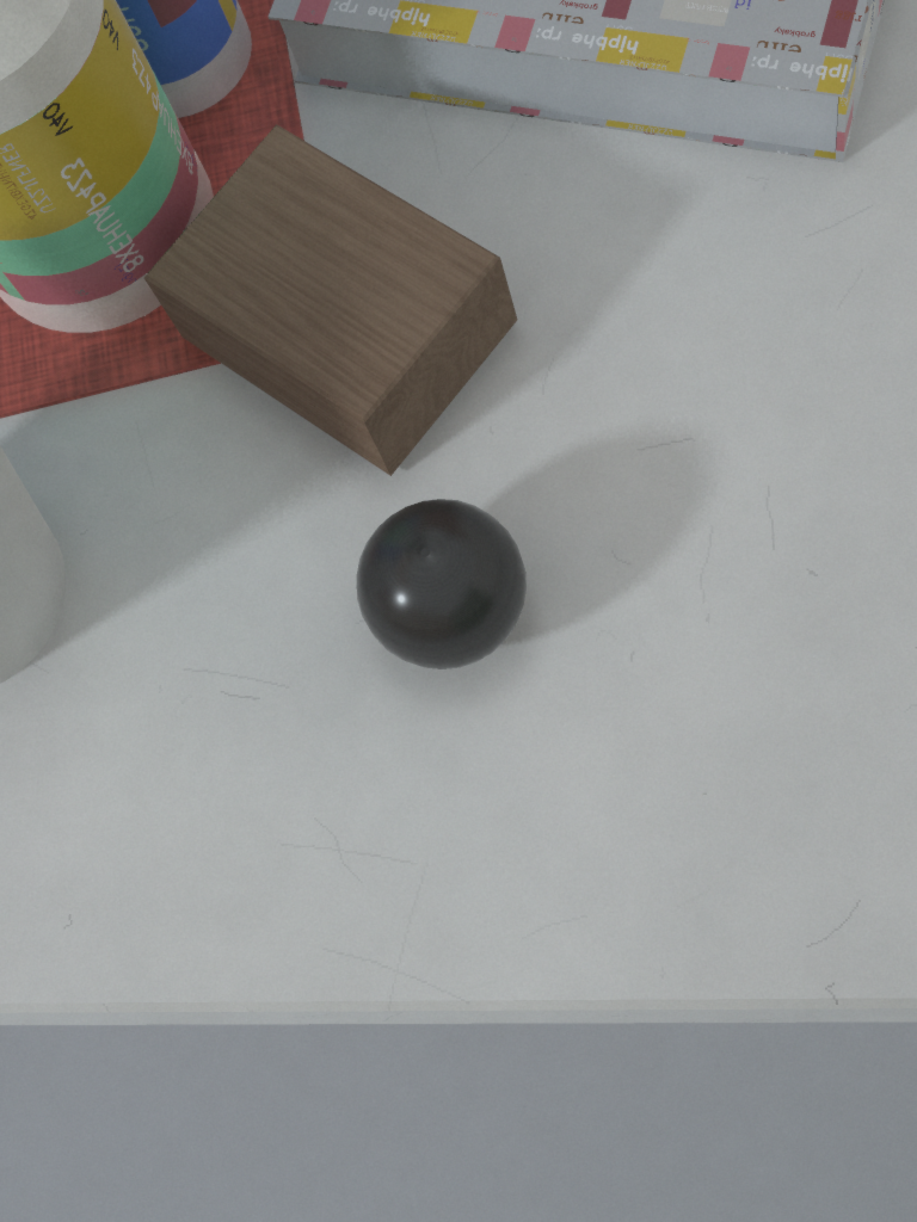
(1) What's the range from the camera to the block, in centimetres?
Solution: 42.3 centimeters.
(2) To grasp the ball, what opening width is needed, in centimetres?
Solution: 3.9 centimeters.
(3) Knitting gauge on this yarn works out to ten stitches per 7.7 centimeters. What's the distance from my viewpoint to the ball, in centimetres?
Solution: 38.8 centimeters.
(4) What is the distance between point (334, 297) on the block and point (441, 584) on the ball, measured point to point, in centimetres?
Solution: 8.3 centimeters.
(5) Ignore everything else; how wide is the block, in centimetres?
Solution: 7.9 centimeters.
